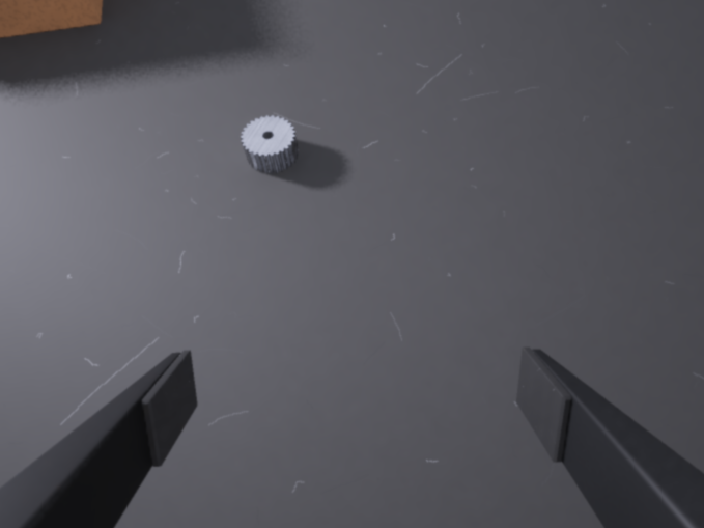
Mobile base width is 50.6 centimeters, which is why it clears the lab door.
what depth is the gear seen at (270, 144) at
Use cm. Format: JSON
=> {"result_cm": 20.6}
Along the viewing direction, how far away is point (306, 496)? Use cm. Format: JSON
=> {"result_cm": 14.6}
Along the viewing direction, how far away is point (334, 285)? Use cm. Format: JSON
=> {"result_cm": 18.4}
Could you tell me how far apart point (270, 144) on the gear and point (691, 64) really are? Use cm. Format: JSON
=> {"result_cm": 24.6}
